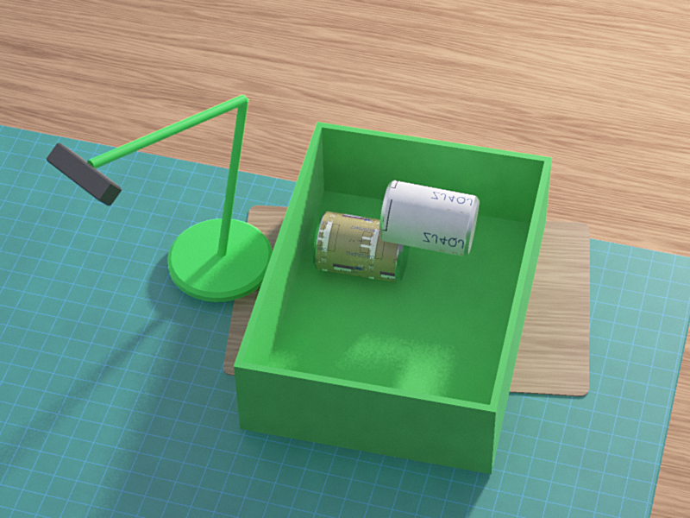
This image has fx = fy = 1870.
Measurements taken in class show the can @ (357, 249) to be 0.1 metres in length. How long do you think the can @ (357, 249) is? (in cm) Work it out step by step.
Physical span: about 10.0 cm (your figure)
There's nothing to calculate: the length is 10.0 cm.
